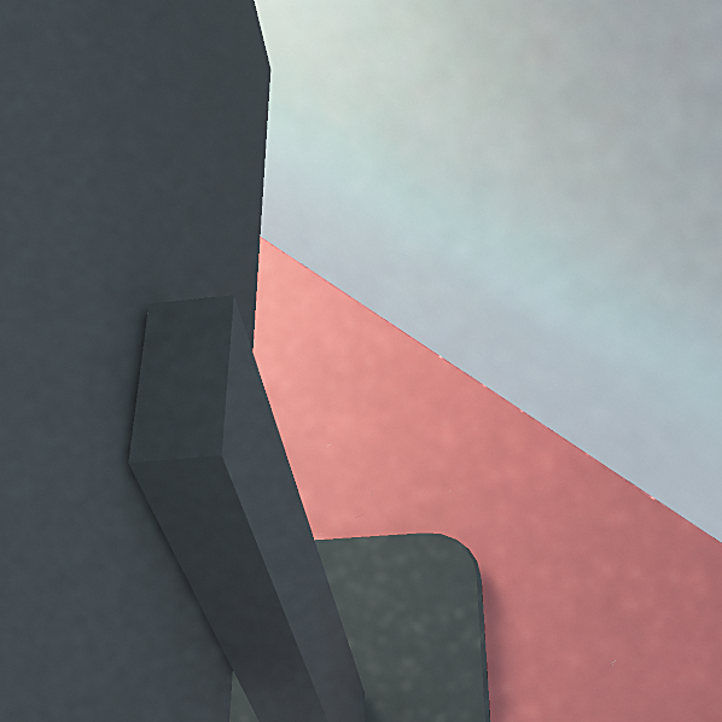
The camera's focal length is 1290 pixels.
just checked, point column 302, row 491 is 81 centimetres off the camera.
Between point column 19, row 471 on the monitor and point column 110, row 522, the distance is 7 centimetres.
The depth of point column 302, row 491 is 81 centimetres.
